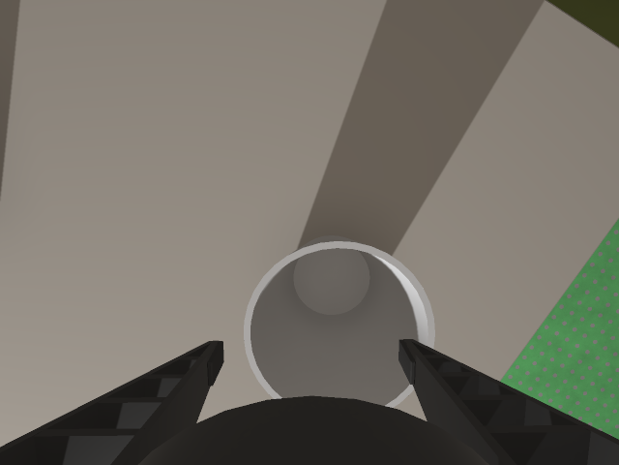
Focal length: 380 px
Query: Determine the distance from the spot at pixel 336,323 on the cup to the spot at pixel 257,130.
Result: 0.139 m
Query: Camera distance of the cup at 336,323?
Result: 0.253 m
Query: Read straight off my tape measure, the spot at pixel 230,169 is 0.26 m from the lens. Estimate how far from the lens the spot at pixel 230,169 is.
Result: 0.26 m
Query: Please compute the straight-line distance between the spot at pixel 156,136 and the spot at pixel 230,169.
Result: 0.055 m
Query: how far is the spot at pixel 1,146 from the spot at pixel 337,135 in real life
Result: 0.233 m
